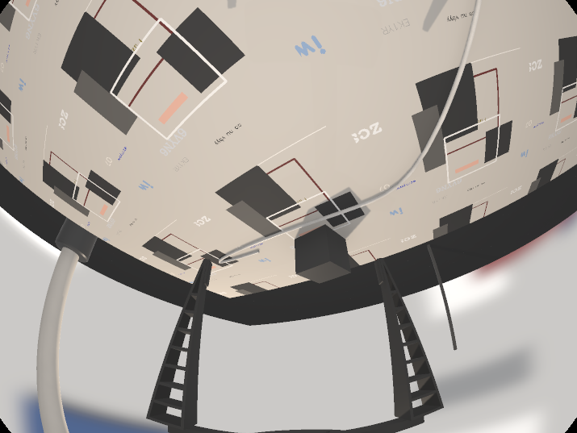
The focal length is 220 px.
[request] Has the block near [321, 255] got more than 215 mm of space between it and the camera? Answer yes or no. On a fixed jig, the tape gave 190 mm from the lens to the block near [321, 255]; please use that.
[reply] no
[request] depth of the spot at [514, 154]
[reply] 122 mm
